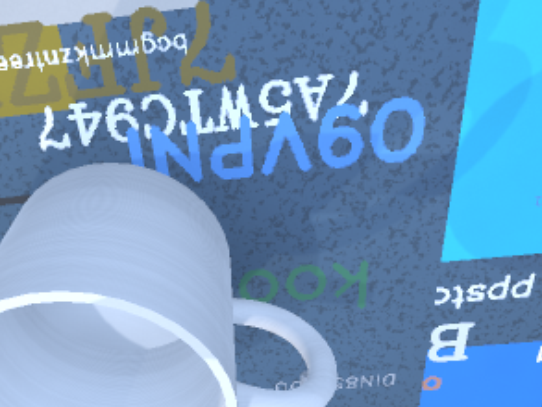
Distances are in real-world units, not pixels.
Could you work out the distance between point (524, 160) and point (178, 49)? 12.6 centimeters
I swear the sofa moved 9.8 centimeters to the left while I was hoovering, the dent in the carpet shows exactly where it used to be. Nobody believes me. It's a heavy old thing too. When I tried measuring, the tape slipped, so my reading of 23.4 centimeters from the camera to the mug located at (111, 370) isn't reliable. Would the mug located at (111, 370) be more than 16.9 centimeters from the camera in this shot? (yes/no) Yes
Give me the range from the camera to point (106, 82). 18.9 centimeters
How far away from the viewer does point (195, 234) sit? 18.4 centimeters
